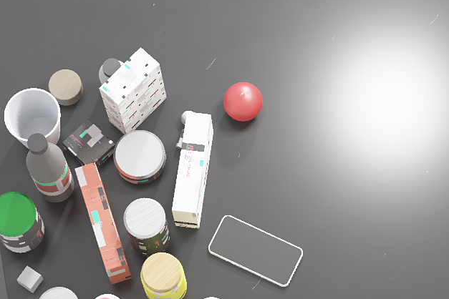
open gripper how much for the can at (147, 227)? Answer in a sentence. The physical width of the can at (147, 227) comes out to 6 centimeters.
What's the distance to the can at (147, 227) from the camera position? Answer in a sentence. The depth of the can at (147, 227) is 292 centimeters.
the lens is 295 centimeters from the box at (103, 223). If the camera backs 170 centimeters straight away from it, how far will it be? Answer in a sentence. That would be 465 centimeters.
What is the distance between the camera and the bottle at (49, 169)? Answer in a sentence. The depth of the bottle at (49, 169) is 292 centimeters.
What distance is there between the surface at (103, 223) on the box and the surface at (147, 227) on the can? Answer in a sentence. The 3D distance between the surface at (103, 223) on the box and the surface at (147, 227) on the can comes to 8 centimeters.
